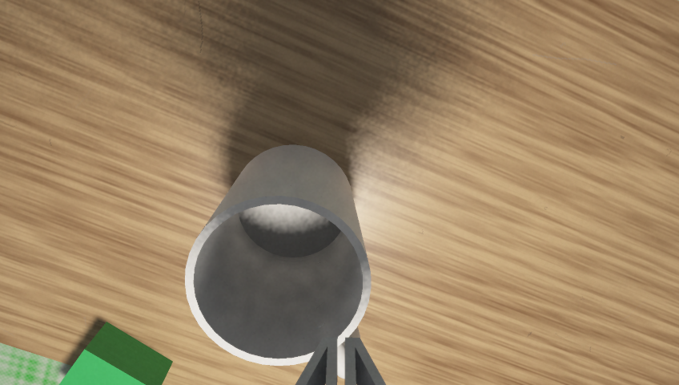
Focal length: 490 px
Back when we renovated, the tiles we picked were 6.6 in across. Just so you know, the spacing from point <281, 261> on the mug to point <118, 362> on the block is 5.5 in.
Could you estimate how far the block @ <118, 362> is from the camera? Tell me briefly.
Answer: The depth is 14.1 in.
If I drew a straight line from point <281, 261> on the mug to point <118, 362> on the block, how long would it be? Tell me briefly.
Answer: Straight line: 5.5 in.
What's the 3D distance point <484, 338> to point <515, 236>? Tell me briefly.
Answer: It comes to 3.5 in.
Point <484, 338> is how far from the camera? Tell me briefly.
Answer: It's 15.8 in away.
